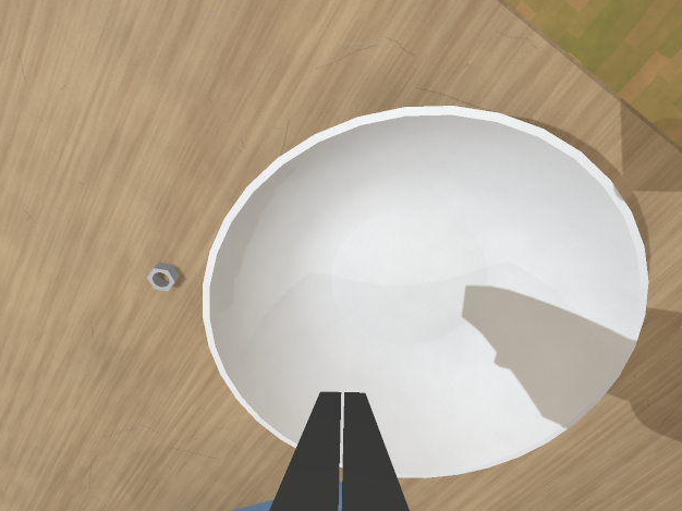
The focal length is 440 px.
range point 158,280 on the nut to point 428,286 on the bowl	14.4 cm
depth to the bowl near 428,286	23.1 cm
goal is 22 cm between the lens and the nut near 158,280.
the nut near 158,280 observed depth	23.9 cm
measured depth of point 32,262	24.1 cm
